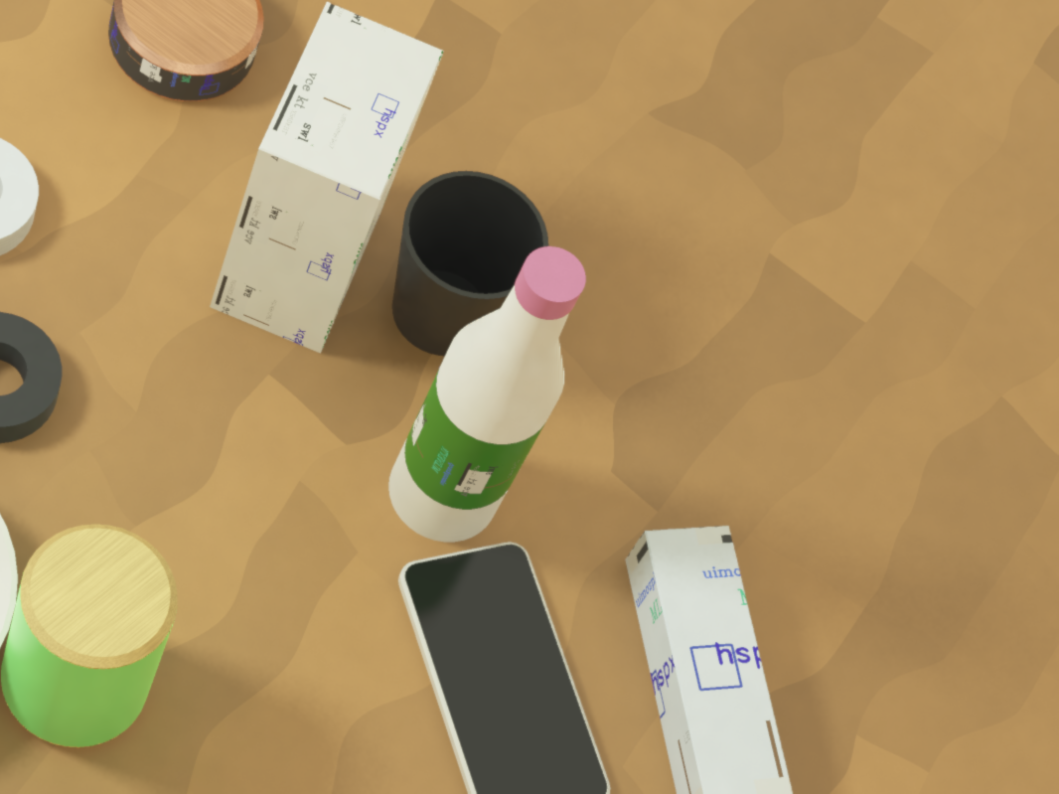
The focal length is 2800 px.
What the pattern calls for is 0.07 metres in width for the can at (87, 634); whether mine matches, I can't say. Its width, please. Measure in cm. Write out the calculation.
Depth ≈ 131.1 cm
Endpoints: (13, 617), (161, 654)
Size in the image = √((161 - 13)² + (654 - 617)²) = 153 px
Real size = depth · size in the image / focal length = 131.1 · 153 / 2800 = 7.2 cm
